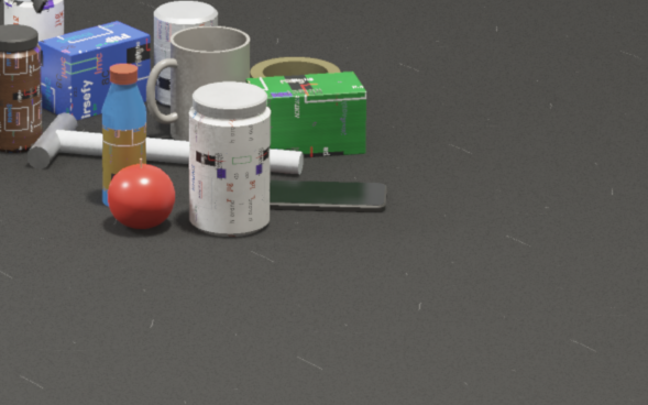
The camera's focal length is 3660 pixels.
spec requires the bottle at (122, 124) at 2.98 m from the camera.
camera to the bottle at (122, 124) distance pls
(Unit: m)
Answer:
about 3.92 m
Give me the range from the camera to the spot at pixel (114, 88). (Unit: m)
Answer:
about 3.92 m
